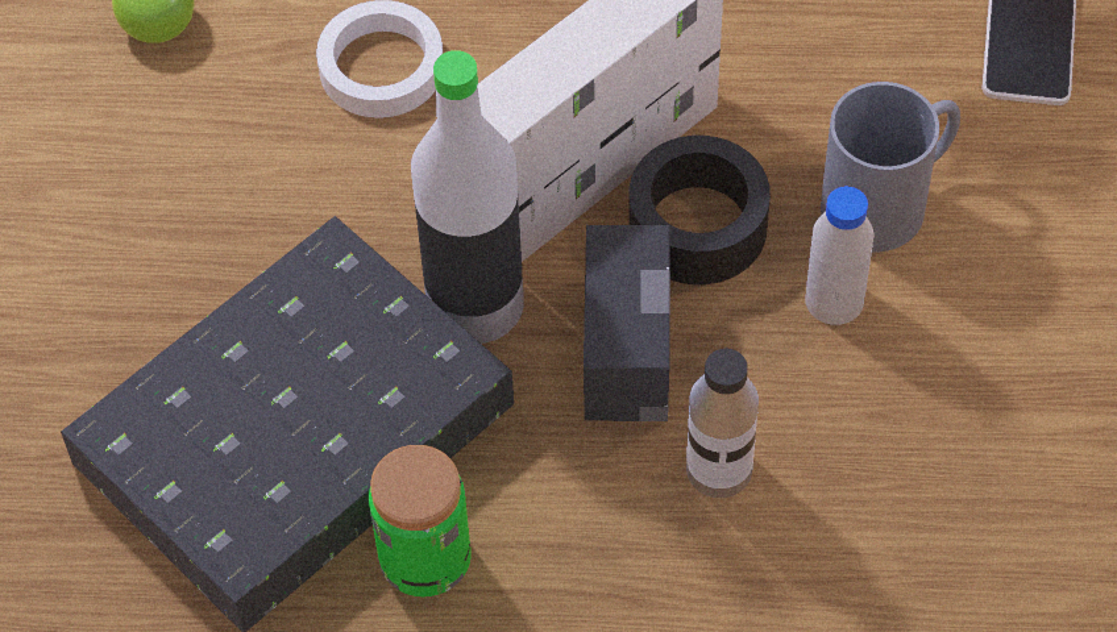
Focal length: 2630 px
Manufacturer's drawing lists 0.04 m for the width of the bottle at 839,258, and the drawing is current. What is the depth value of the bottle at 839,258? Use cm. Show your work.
Actual span = 4.0 cm (from the question)
Endpoints: (810, 252), (870, 259)
Span in the image = sqrt((870 - 810)**2 + (259 - 252)**2) = 60 px
Depth = focal length * actual span / span in the image = 2630 * 4.0 / 60 = 175.3 cm
